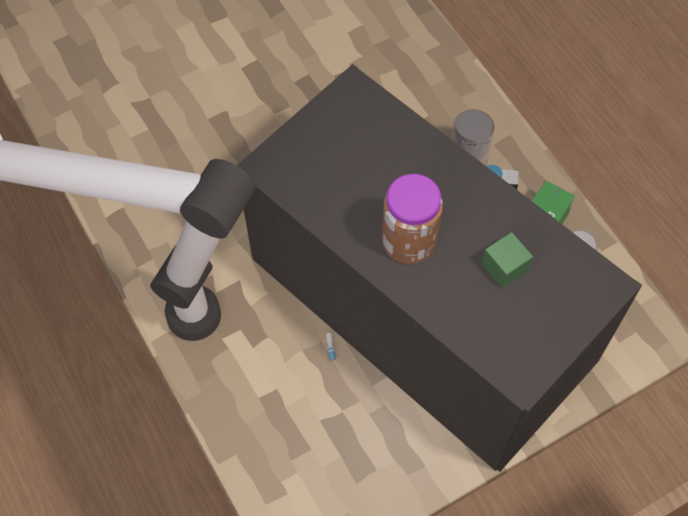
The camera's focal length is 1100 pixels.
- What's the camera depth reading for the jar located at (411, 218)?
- Somewhere near 136 centimeters.
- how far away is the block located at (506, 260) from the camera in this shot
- 142 centimeters or so.
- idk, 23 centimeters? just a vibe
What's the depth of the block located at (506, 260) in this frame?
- That's 142 centimeters.
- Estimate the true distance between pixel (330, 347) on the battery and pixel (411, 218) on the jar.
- approx 41 centimeters
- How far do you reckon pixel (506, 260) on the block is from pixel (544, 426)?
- ~36 centimeters
